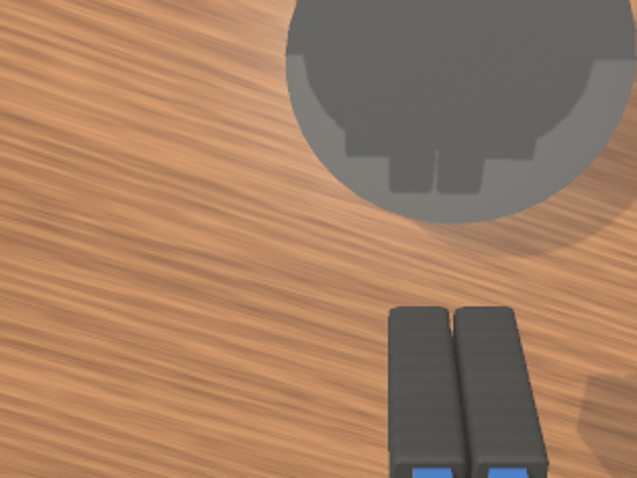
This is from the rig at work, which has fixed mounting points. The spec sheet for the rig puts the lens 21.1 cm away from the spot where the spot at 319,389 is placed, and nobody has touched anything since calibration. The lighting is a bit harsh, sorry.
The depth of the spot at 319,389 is 21.1 cm.
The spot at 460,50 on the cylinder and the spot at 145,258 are 9.5 cm apart.
